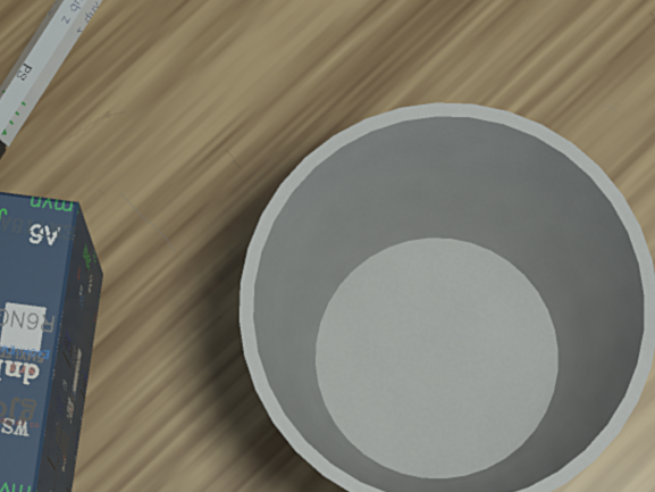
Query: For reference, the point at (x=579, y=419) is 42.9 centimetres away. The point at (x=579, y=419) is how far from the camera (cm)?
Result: 42.9 centimetres
